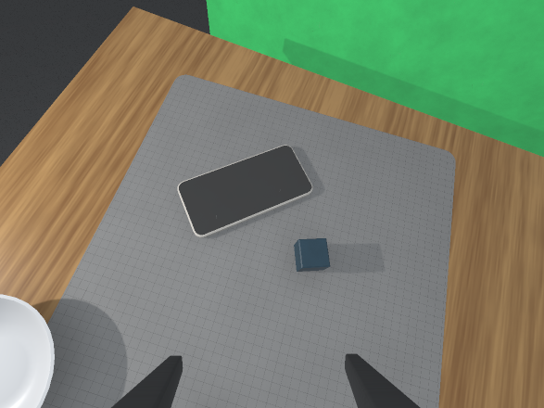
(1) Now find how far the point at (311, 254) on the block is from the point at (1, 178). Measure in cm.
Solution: about 37.2cm
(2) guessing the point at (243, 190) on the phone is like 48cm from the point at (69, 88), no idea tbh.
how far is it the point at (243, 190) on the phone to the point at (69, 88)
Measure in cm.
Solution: about 27.8cm
